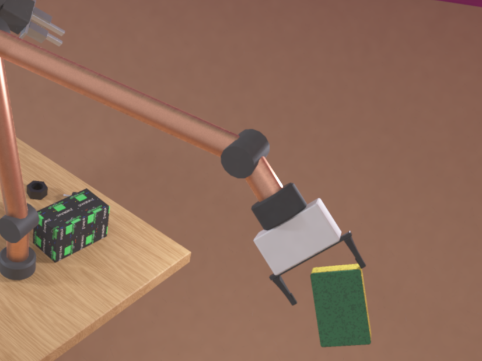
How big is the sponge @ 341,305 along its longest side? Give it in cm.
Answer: 11.3 centimeters.
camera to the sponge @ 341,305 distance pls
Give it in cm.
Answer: 117.1 centimeters.
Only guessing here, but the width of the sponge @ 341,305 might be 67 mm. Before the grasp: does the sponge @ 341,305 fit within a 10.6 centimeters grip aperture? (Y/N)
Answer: Y.
